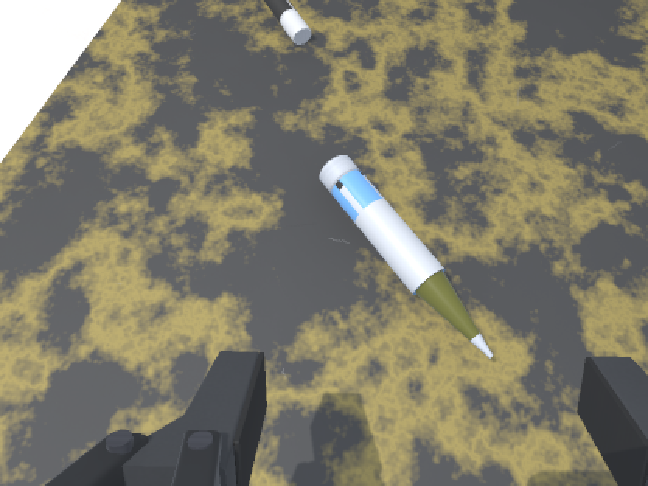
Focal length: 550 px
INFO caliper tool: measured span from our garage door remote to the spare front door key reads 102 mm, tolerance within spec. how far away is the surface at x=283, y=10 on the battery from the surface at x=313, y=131 ~70 mm.
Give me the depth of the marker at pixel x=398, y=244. ~206 mm.
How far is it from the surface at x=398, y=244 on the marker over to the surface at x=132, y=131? ~129 mm.
